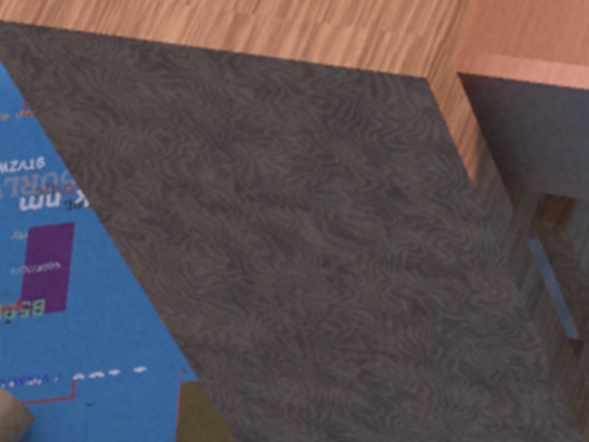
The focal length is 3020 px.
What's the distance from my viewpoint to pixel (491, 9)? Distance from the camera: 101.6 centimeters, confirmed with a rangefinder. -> Using the given value, 101.6 centimeters.
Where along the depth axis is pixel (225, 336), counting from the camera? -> The depth is 109.6 centimeters.
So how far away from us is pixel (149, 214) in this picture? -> The depth is 103.2 centimeters.
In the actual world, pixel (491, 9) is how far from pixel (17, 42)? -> It comes to 16.4 centimeters.
